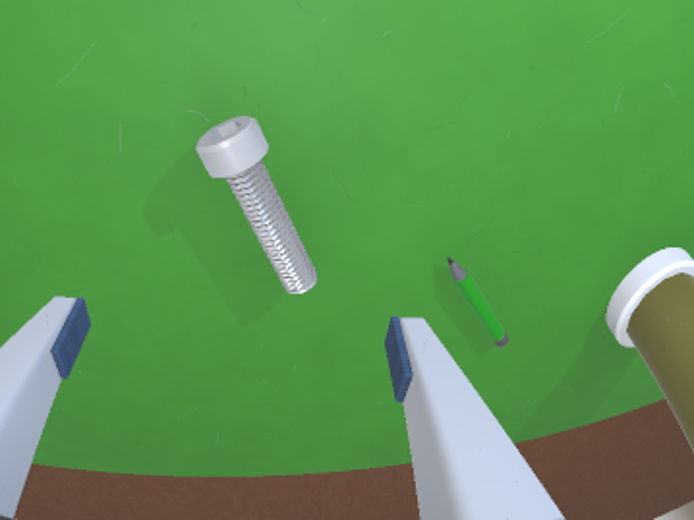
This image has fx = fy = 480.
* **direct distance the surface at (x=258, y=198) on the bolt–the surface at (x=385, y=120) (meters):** 0.074
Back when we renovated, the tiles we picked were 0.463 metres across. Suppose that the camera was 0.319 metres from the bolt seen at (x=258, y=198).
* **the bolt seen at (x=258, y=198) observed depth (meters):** 0.319
